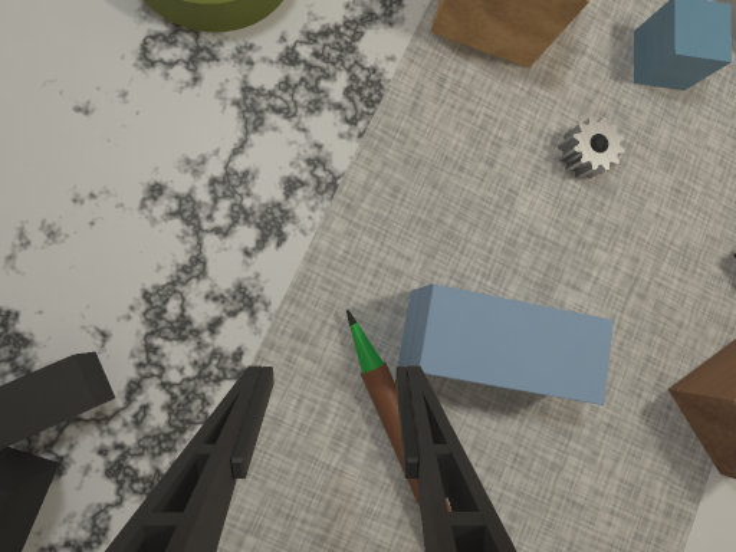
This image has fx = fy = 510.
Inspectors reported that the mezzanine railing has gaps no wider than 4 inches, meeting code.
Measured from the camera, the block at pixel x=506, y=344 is 9 inches away.
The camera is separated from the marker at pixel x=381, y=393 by 10 inches.
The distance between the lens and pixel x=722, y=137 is 12 inches.
